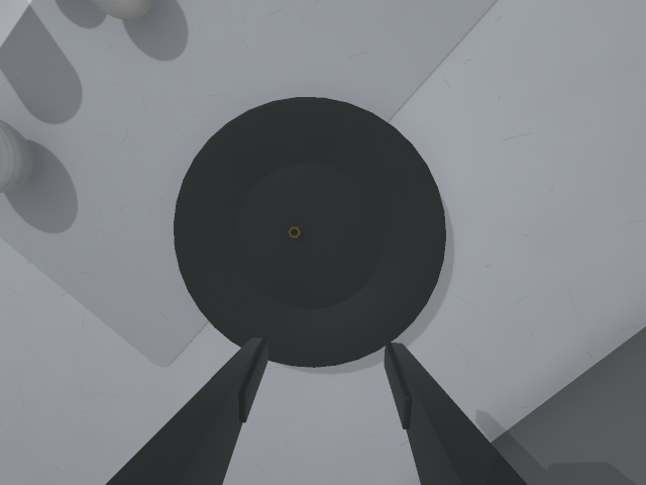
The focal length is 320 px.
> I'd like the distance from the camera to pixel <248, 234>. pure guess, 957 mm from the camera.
289 mm
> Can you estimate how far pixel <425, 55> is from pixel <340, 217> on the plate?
150 mm
